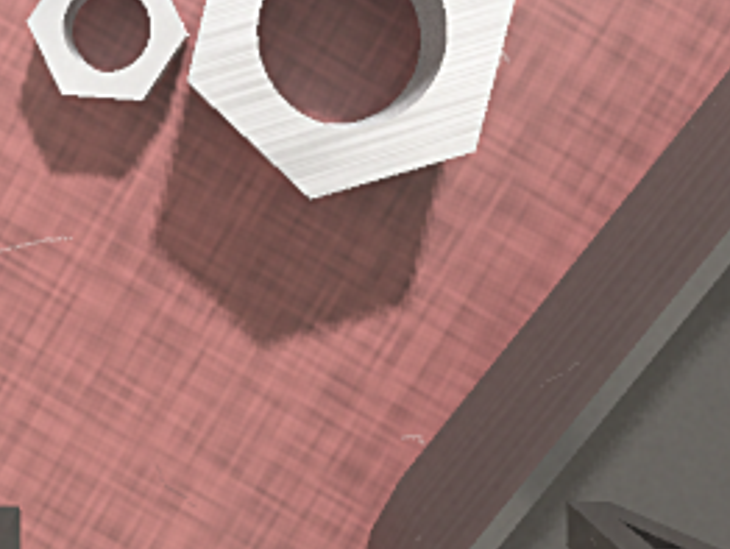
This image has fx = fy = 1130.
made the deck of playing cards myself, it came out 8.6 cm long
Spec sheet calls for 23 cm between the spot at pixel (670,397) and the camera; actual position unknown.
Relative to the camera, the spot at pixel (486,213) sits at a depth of 17.2 cm.
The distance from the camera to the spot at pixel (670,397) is 17.6 cm.
